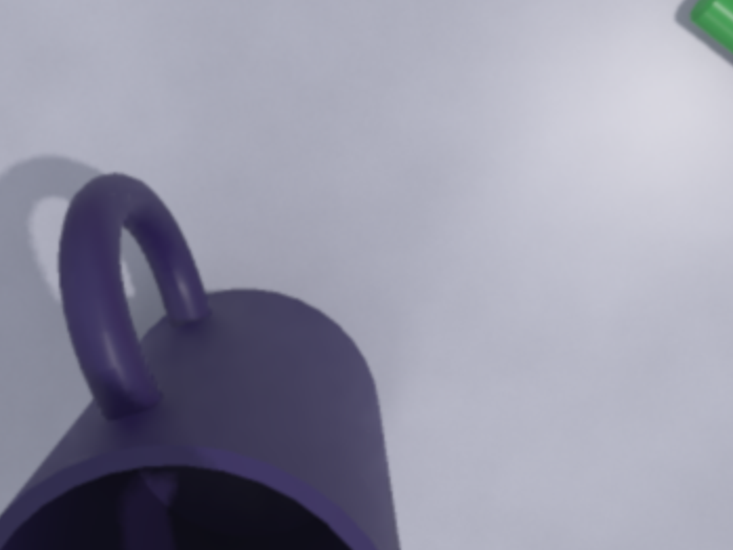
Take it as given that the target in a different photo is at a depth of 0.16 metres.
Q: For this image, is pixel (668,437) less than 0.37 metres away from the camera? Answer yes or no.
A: Yes.
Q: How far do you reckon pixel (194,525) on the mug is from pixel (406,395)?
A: About 0.07 metres.
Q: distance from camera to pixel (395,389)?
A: Roughly 0.24 metres.
